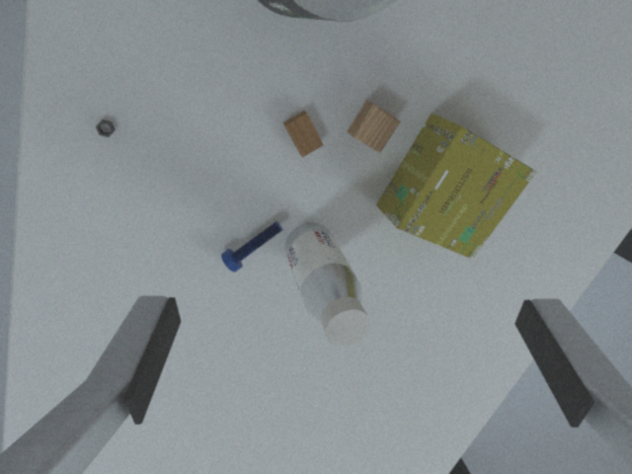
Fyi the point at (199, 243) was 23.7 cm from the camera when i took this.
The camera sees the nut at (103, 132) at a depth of 19.4 cm.
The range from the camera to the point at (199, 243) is 23.7 cm.
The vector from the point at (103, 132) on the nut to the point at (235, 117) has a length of 6.4 cm.
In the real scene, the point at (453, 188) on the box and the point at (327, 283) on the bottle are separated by 9 cm, point to point.
